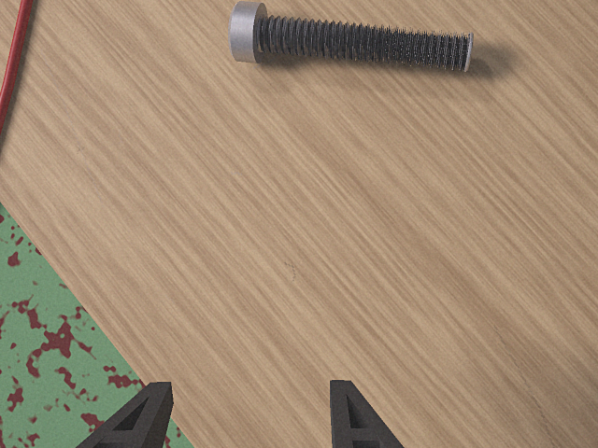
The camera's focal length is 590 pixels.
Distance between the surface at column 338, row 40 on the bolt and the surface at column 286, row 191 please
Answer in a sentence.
The distance is about 4.2 centimetres.
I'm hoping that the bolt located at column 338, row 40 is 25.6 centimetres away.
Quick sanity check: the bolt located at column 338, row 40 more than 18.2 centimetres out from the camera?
no
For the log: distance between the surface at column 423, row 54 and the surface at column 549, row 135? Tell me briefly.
About 3.9 centimetres, straight-line.
